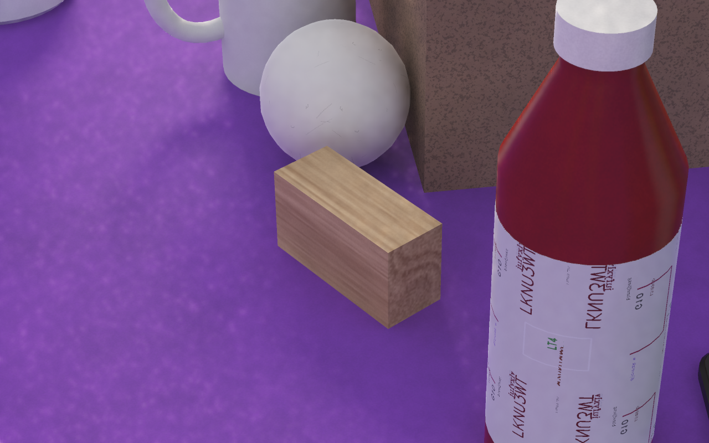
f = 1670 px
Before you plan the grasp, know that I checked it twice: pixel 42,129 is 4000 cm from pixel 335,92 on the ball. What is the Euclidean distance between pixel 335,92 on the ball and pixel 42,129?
It looks closer to 15.7 cm, so I'd double-check that 4000 cm.

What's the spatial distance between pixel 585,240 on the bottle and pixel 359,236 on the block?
15.5 cm

